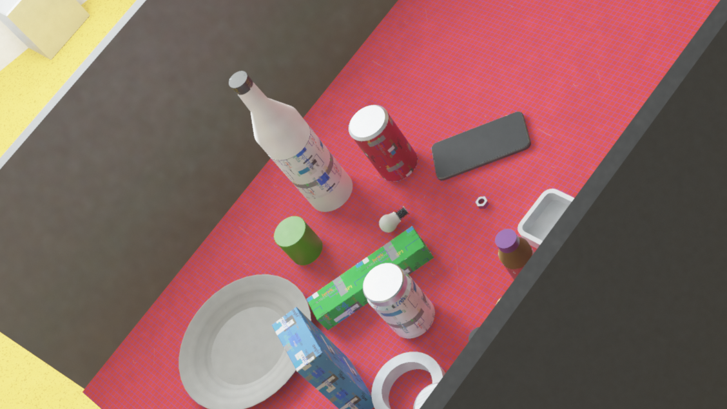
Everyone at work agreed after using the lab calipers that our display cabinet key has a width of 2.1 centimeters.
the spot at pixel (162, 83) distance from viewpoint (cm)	201.1
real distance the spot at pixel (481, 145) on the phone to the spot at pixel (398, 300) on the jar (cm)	32.6
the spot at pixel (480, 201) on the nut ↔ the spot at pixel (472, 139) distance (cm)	11.6
